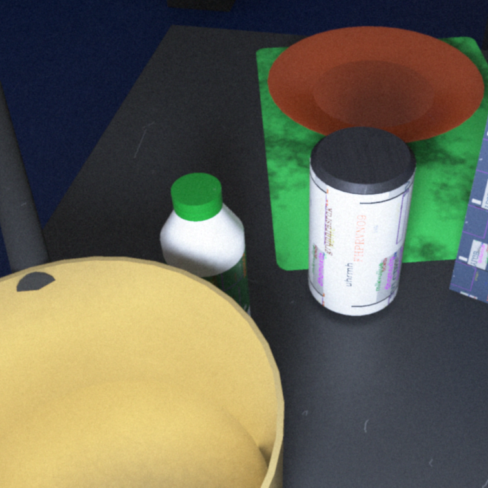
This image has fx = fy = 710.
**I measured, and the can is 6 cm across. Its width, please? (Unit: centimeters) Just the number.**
6

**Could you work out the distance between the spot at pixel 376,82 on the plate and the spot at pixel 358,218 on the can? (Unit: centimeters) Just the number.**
30.2

